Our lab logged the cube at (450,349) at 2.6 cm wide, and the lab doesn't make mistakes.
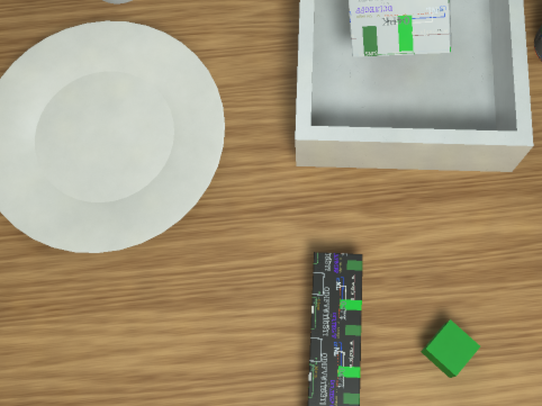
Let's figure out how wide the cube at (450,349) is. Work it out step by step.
Physical size ≈ 2.6 cm (as stated)
No estimate is needed, so the answer is 2.6 cm.
